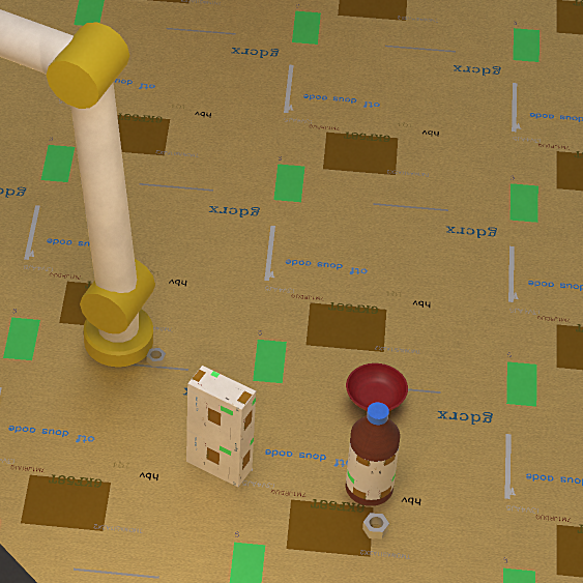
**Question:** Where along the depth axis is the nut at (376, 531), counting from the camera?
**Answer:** 3.25m

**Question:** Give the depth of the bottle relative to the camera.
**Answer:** 3.22m

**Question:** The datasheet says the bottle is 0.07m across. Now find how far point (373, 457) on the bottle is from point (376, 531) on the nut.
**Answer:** 0.12m

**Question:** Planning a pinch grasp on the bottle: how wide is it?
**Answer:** 0.07m

